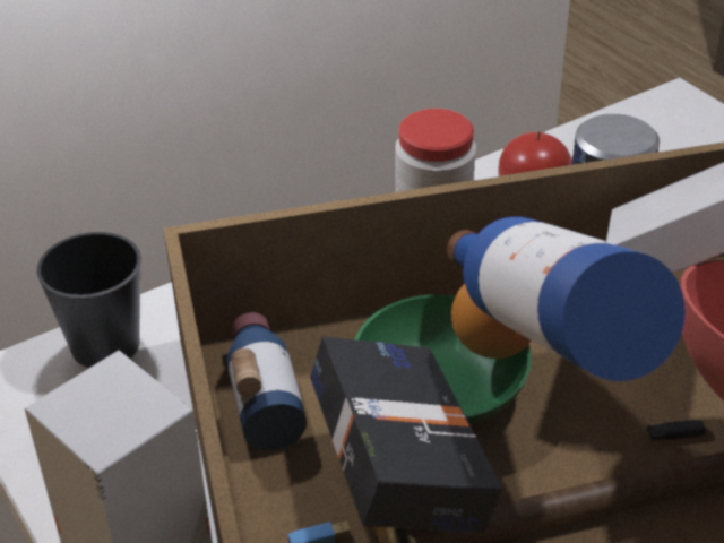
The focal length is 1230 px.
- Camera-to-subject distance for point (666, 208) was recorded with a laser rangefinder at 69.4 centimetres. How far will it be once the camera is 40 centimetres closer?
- 29.4 centimetres
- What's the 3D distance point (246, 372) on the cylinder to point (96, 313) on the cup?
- 10.9 centimetres
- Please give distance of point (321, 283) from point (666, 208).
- 22.3 centimetres
